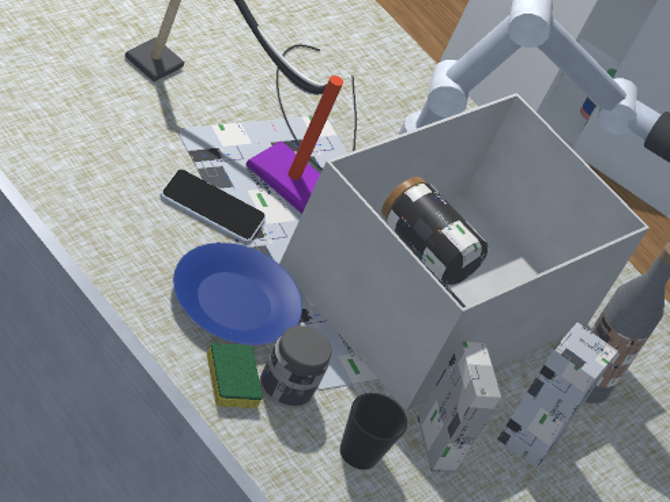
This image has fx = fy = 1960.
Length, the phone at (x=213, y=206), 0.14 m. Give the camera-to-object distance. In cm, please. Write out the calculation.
Real span = 14.0 cm (from the question)
Edge pixels: (168, 181), (256, 229)
Span in the image = √((256 − 168)² + (229 − 181)²) = 100 px
Distance = focal length × real span / span in the image = 1960 × 14.0 / 100 = 274.4 cm
